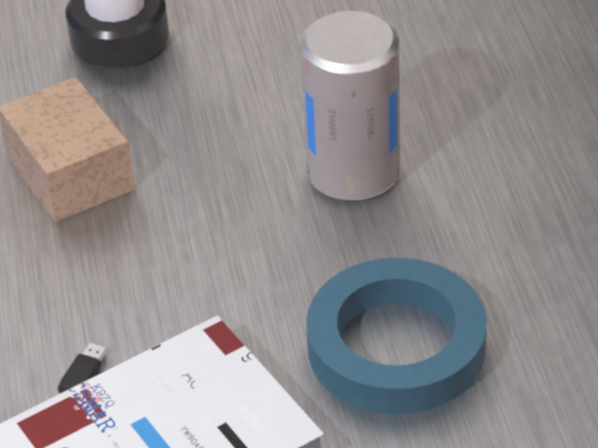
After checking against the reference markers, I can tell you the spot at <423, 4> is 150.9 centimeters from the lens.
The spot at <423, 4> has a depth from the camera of 150.9 centimeters.
